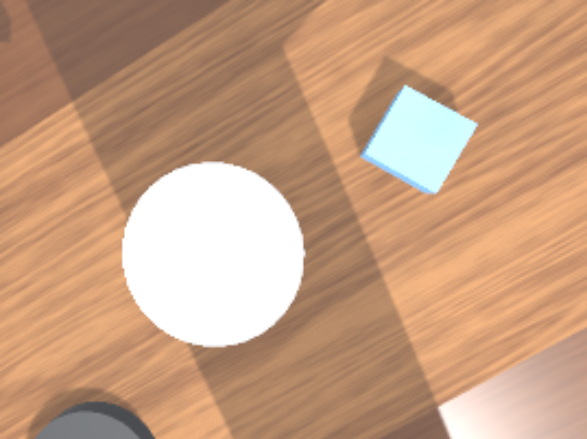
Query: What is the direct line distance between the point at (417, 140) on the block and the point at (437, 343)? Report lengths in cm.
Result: 10.8
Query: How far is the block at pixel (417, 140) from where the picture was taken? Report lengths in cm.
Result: 36.4
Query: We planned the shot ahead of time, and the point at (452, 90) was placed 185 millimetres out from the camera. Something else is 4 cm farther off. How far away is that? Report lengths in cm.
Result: 22.5
